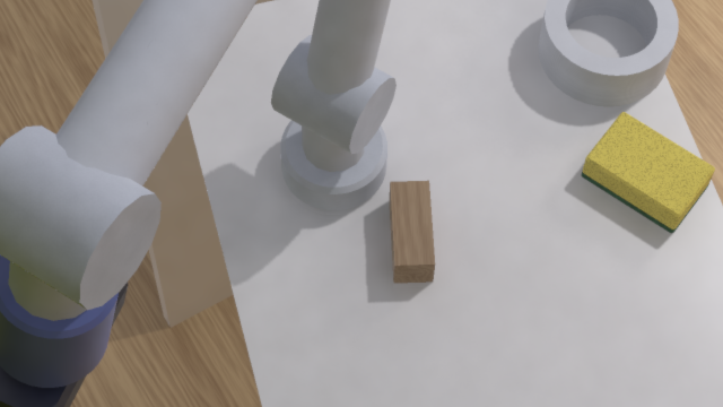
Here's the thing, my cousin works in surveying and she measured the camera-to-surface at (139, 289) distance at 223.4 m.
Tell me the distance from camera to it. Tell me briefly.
I think there's been a mix-up: it looks like 223.4 cm, not 223.4 m.
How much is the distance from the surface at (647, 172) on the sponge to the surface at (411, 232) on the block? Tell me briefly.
approx 19.6 cm
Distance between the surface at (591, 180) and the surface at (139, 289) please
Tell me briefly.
Looks like 107.4 cm.
